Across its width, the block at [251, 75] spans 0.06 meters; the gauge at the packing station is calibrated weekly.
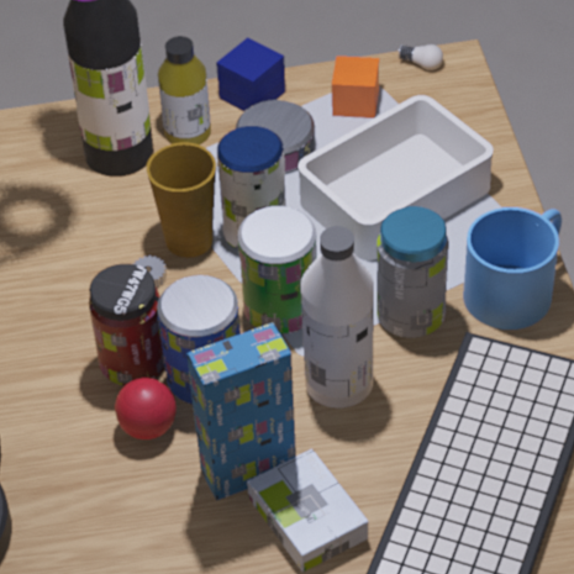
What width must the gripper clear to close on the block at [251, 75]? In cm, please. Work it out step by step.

Physical span ≈ 6.0 cm (as stated)
Answer: 6.0 cm
